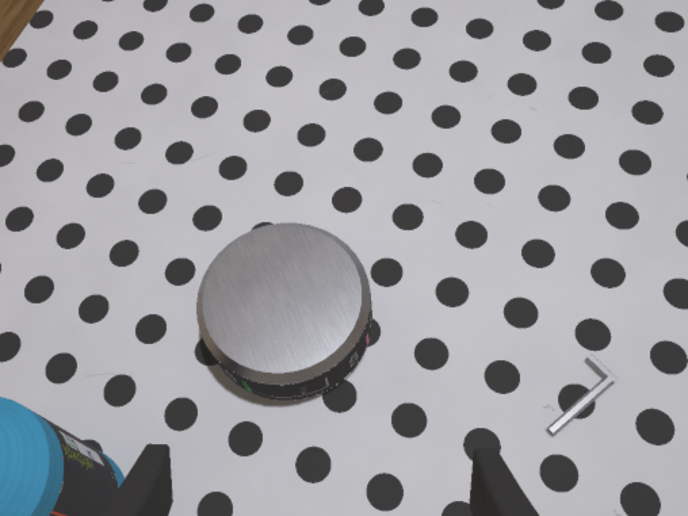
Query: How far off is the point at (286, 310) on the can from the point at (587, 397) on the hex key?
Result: 147 millimetres.
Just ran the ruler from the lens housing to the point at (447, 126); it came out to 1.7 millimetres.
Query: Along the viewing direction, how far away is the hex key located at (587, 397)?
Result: 346 millimetres.
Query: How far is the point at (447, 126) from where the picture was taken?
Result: I think there's been a mix-up: it looks like 427 millimetres, not 1.7 millimetres.
